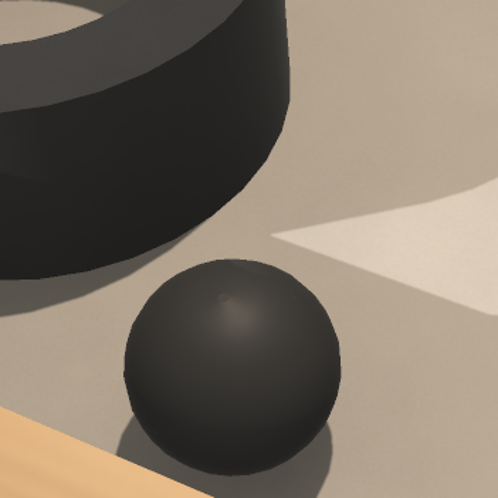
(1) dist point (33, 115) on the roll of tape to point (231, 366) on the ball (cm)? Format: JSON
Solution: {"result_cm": 7}
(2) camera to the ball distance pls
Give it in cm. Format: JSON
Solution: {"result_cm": 26}
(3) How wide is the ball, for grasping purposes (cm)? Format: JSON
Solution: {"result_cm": 4}
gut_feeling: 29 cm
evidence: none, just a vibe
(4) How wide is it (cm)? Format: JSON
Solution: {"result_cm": 4}
